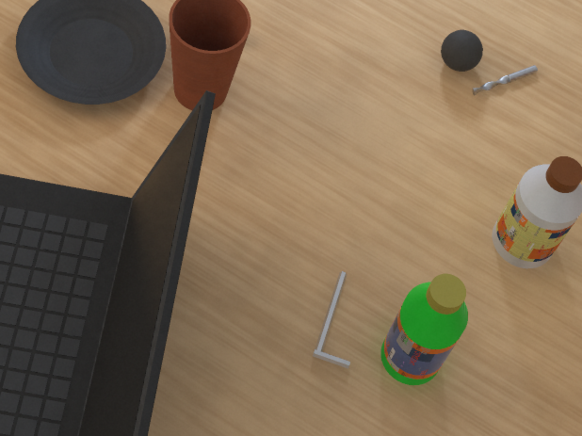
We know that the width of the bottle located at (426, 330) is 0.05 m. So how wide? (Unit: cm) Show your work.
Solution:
Real size ≈ 5.0 cm (given)
Answer: 5.0 cm
